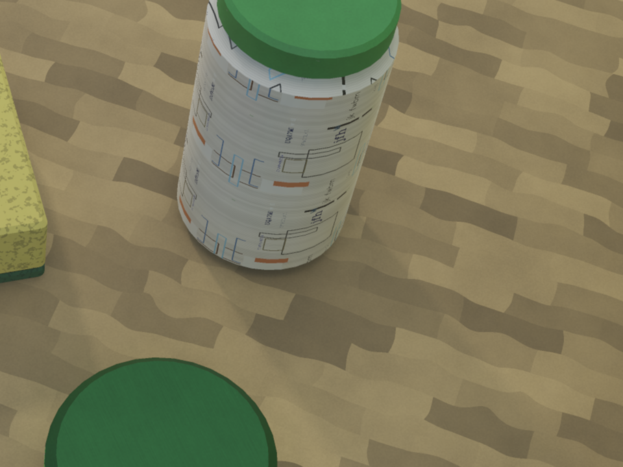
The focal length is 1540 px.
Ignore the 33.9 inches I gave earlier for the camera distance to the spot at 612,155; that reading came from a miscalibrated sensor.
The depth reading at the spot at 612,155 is 28.9 inches.
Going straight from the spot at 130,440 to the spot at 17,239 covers 4 inches.
